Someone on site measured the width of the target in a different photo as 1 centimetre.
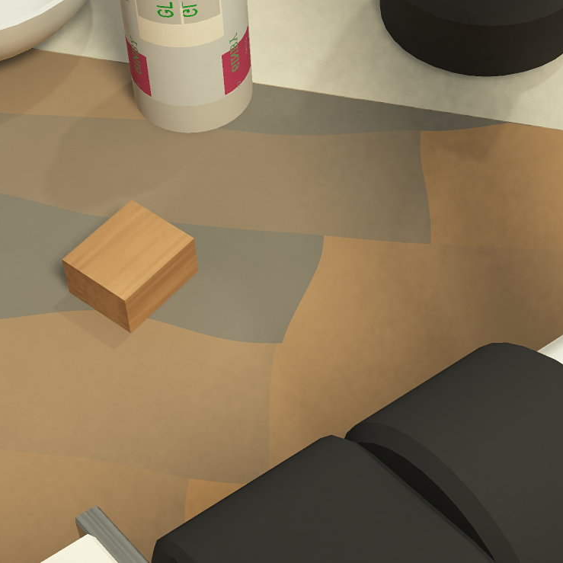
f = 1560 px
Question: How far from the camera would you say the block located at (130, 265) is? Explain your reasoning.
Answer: Physical size ≈ 4.2 cm
Opposite edges: (88, 304), (173, 225)
Size in the image = sqrt((173 - 88)^2 + (304 - 225)^2) = 116 px
Depth = focal length * physical size / size in the image = 1560 * 4.2 / 116 = 56.5 cm
